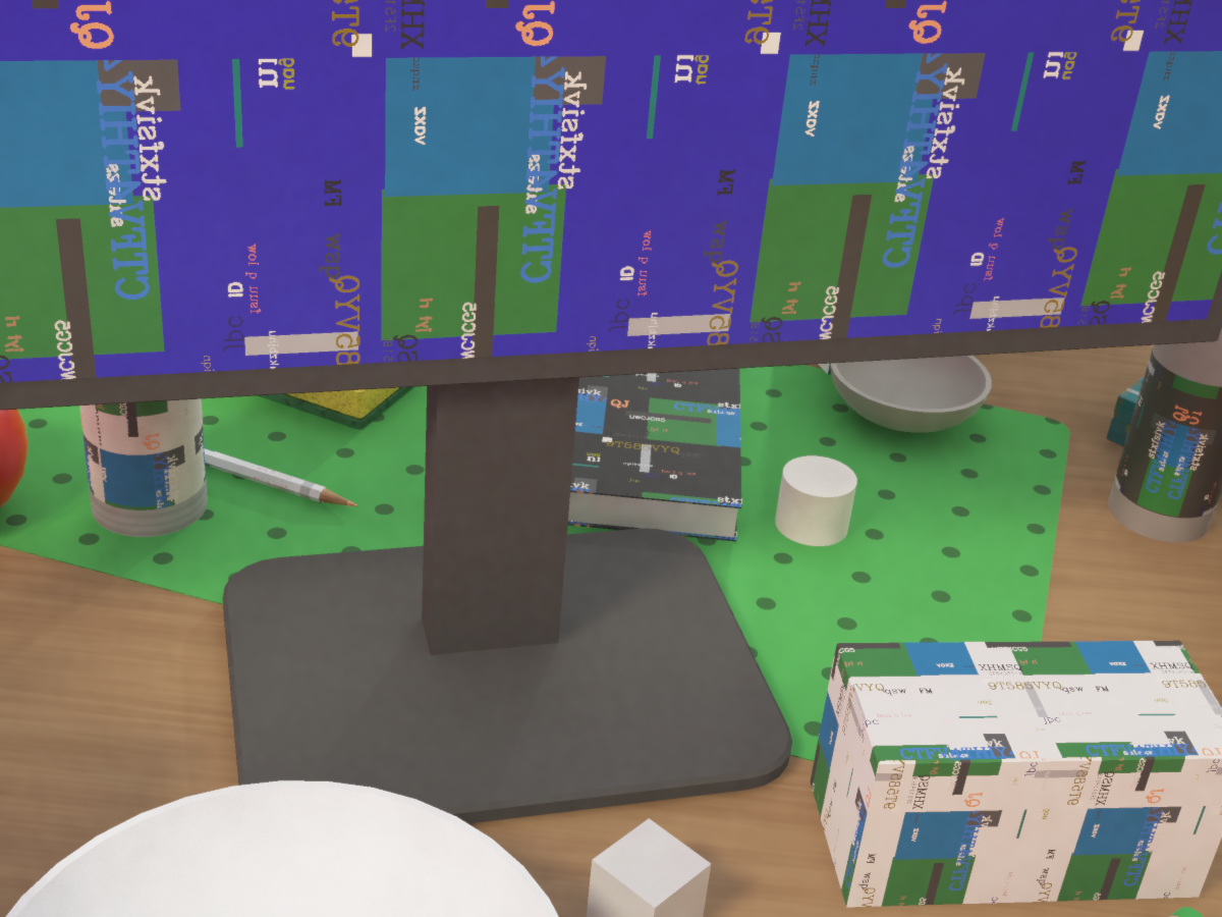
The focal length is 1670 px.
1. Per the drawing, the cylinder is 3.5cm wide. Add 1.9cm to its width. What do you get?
5.4cm
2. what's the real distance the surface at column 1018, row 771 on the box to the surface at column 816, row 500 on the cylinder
approximately 23.1cm
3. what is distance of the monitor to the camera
approximately 60.4cm
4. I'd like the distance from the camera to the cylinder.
approximately 79.5cm
